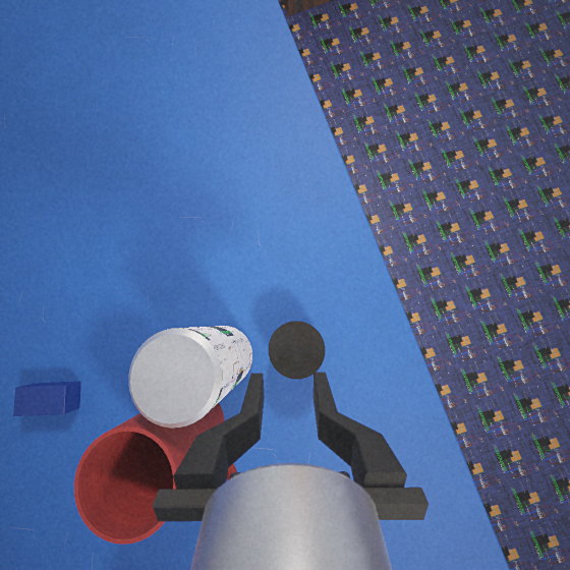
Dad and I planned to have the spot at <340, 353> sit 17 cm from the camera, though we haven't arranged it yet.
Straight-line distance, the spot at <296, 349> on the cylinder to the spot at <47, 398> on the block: 27.2 cm.
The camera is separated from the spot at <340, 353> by 29.4 cm.
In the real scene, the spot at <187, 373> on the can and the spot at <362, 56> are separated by 168.9 cm, point to point.
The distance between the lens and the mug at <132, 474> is 23.4 cm.
